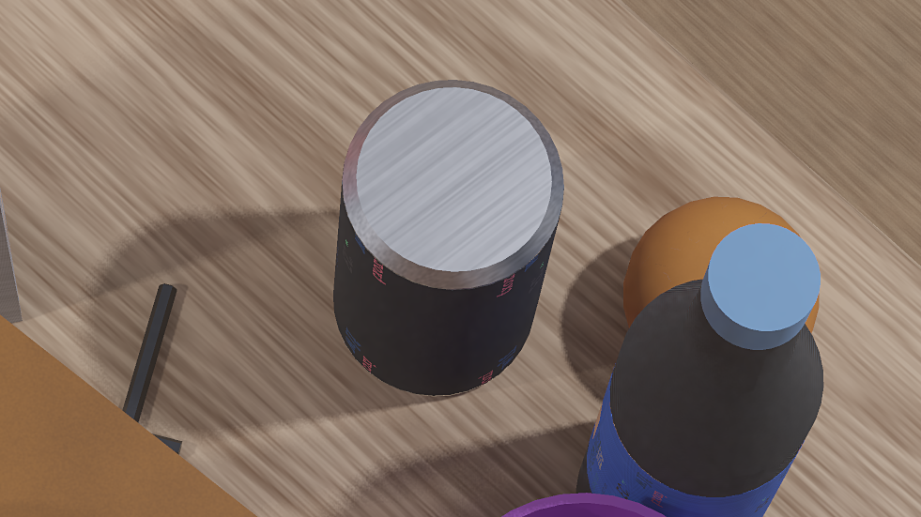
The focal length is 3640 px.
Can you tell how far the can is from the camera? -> Close to 1.072 metres.
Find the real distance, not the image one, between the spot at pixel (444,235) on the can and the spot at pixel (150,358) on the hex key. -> Around 0.147 metres, point to point.
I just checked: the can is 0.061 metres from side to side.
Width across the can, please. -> It's 0.061 metres, as stated.
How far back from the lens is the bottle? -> It's 0.953 metres away.
